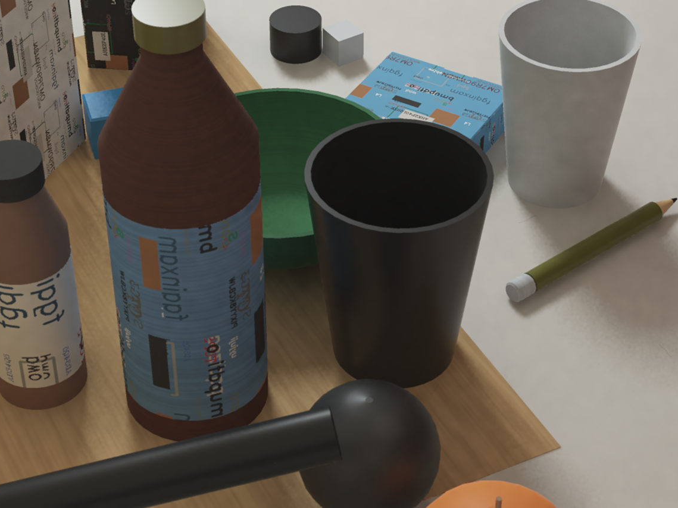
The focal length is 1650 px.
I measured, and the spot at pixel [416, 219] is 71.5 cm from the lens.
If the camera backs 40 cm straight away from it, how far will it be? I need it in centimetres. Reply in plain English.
That would be 111.5 cm.

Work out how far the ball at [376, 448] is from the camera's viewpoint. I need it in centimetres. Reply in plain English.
In camera coordinates, the ball at [376, 448] has a depth of 61.1 cm.

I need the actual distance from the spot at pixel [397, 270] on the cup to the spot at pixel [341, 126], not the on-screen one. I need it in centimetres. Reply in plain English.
Between the spot at pixel [397, 270] on the cup and the spot at pixel [341, 126], the distance is 16.8 cm.

